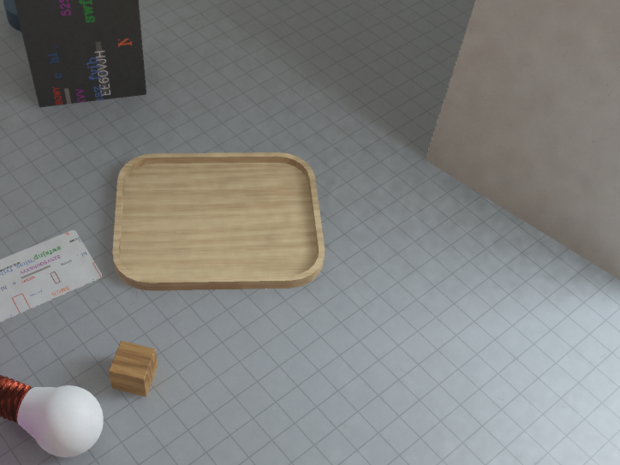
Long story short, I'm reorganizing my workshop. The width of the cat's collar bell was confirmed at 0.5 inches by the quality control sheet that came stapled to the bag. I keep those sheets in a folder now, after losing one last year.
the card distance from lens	23.3 inches
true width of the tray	6.4 inches
